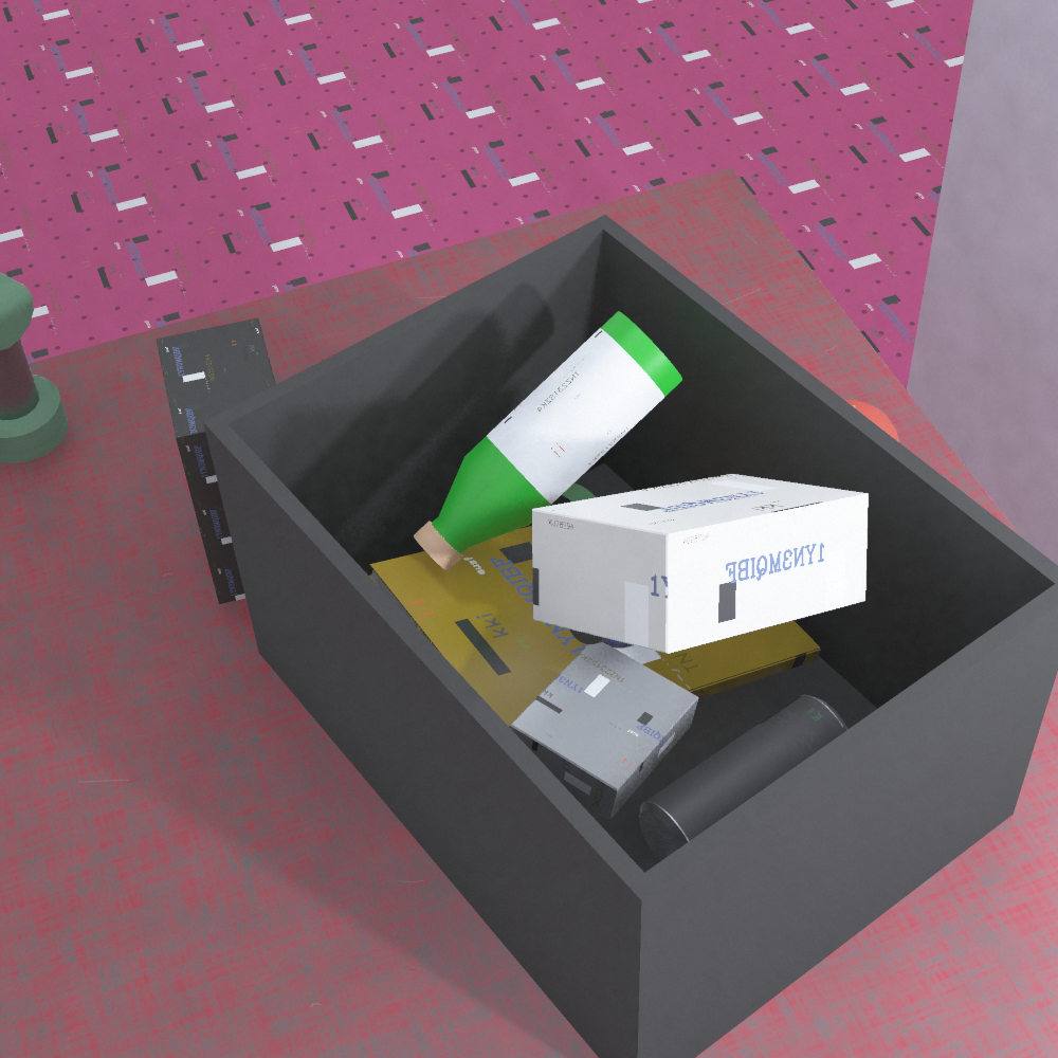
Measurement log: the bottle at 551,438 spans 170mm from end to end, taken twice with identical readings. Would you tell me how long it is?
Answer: It's 170mm long.
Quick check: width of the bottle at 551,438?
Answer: 51mm
